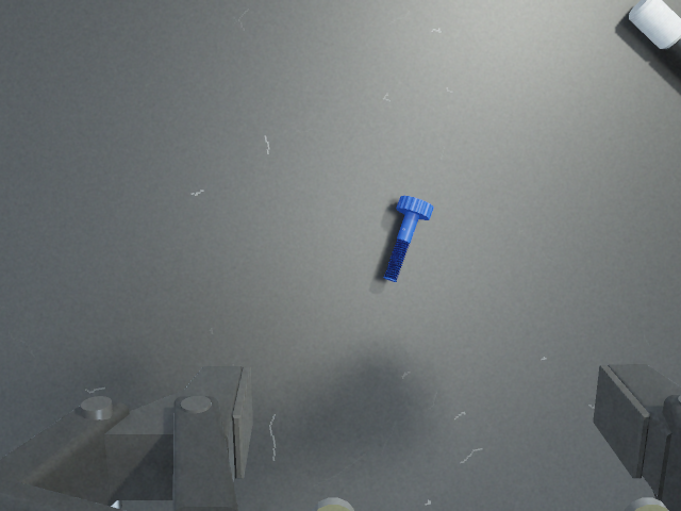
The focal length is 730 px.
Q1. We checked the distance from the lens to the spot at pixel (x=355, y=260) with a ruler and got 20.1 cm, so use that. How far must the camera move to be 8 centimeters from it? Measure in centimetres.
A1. 12.1 centimeters.

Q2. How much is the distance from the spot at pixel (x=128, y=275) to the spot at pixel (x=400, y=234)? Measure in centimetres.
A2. 7.3 centimeters.

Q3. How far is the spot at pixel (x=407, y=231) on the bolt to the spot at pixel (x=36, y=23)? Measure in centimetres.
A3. 11.1 centimeters.

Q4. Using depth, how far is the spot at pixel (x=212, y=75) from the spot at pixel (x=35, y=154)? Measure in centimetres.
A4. 5.1 centimeters.

